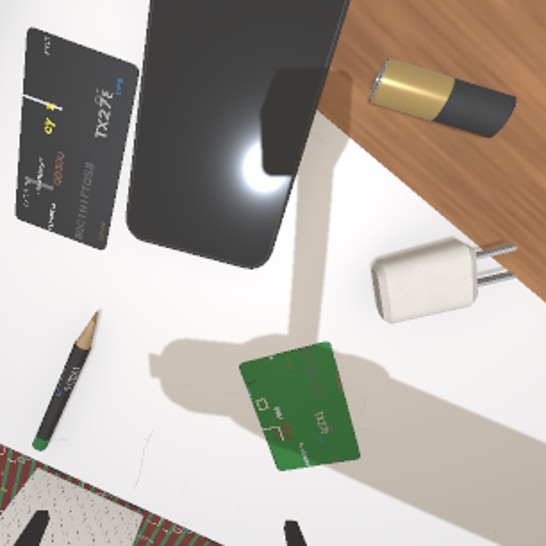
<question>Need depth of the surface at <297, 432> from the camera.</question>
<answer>0.234 m</answer>
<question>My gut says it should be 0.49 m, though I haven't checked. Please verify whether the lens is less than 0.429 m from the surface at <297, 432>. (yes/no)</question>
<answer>yes</answer>
